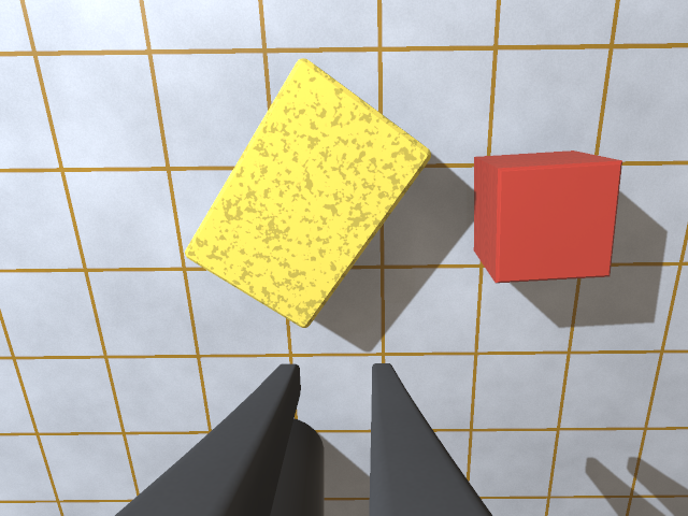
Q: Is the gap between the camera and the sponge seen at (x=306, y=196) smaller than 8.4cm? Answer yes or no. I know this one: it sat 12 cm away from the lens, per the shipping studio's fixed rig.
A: No
